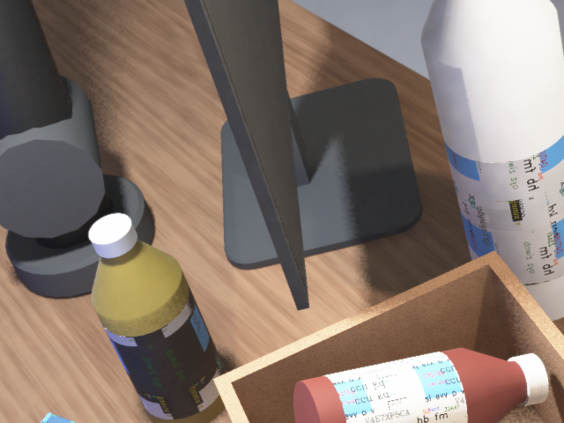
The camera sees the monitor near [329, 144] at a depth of 115 centimeters.
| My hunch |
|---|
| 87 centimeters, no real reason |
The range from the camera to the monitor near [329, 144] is 115 centimeters.
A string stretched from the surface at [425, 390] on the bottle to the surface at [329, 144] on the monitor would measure 45 centimeters.
